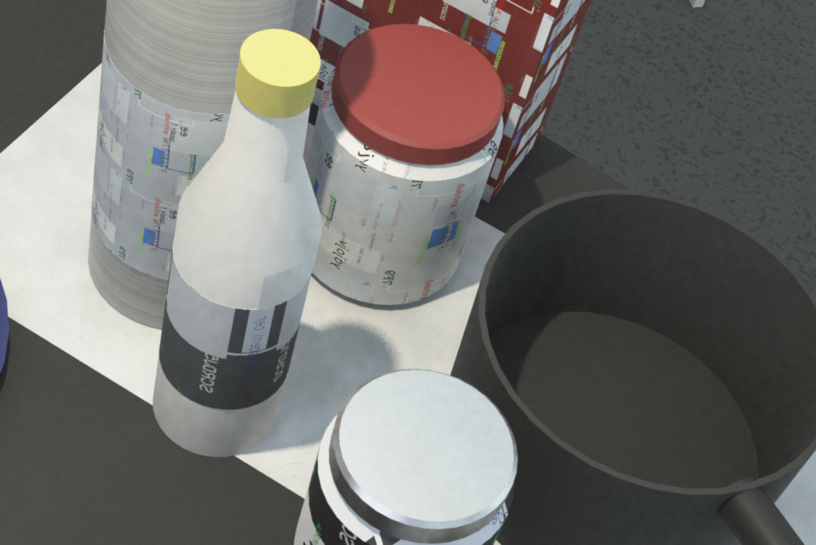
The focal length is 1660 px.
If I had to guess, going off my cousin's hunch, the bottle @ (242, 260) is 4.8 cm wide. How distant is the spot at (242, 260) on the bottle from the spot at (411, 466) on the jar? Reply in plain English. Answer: Measured point to point, the spot at (411, 466) on the jar and the spot at (242, 260) on the bottle are 11.2 cm apart.
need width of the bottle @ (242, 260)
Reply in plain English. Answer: The bottle @ (242, 260) has a width of 5.8 cm.
